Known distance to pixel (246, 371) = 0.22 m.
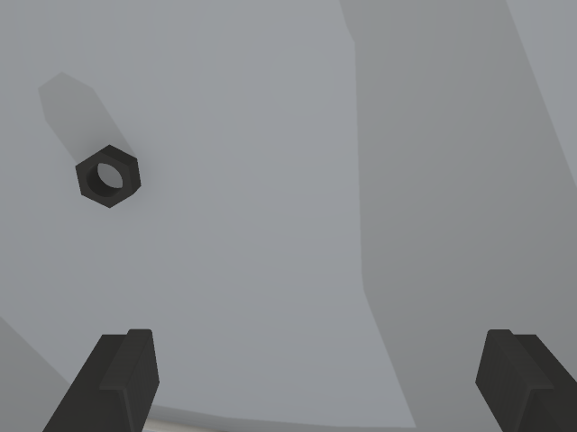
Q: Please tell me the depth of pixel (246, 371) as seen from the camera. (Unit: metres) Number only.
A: 0.22
